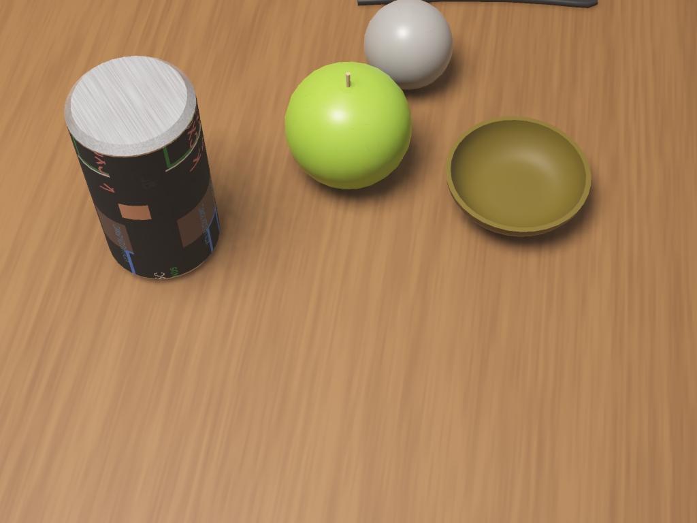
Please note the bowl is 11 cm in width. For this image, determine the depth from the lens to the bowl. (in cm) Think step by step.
True size = 11.0 cm, as given
Edges: (446, 176), (590, 176)
Apparent size = 590 - 446 = 144 px
Focal length ≈ 1070 px
Depth = focal length × true size / apparent size = 1070 × 11.0 / 144 = 81.7 cm
